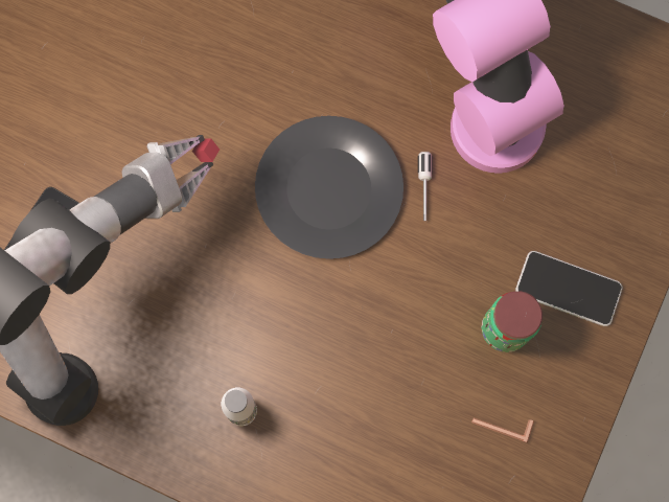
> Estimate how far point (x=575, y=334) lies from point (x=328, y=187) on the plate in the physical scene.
0.43 metres
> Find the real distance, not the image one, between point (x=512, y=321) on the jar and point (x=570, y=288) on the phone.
0.17 metres
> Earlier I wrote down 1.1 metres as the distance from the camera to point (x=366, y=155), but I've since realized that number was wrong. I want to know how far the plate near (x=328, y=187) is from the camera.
1.8 metres
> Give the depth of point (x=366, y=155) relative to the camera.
1.81 metres
